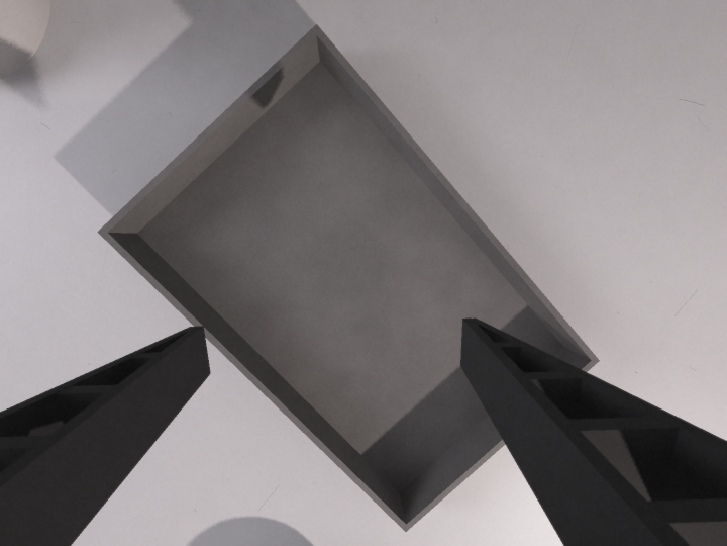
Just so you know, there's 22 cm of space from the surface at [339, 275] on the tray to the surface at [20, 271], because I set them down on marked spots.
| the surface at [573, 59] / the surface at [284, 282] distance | 26.1 cm. |
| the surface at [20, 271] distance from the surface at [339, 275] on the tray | 22 cm. |
